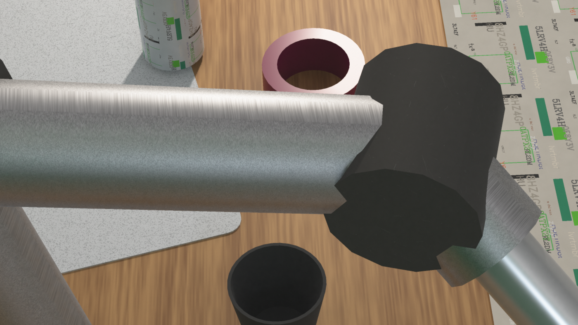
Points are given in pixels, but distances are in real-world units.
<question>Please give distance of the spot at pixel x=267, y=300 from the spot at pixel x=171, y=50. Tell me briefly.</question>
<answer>About 12.8 in, straight-line.</answer>
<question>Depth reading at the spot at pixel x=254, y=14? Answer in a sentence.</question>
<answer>I'd estimate 57.8 in.</answer>
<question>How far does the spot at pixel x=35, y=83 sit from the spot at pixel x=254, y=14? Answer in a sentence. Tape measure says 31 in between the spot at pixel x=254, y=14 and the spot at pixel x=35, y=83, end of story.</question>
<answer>You said it's 31 in.</answer>
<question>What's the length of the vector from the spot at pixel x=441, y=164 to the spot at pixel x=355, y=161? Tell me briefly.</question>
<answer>Straight line: 1.8 in.</answer>
